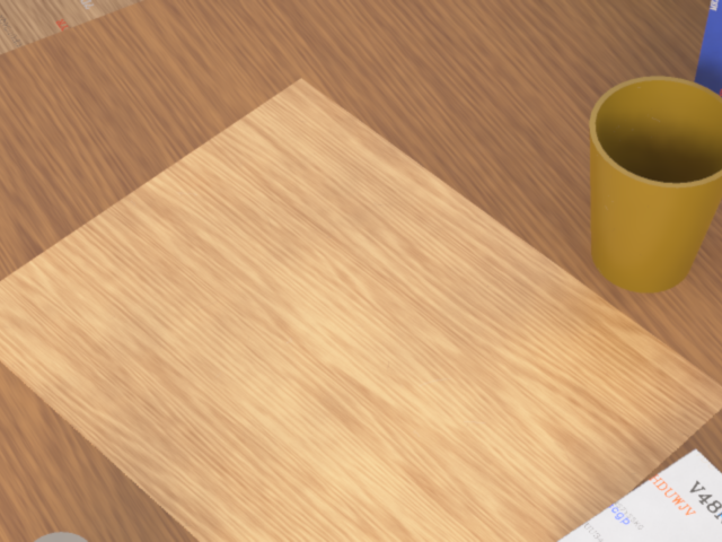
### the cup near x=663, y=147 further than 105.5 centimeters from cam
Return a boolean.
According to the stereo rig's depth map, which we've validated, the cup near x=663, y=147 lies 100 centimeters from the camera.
false

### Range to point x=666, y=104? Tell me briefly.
98.3 centimeters from the camera.

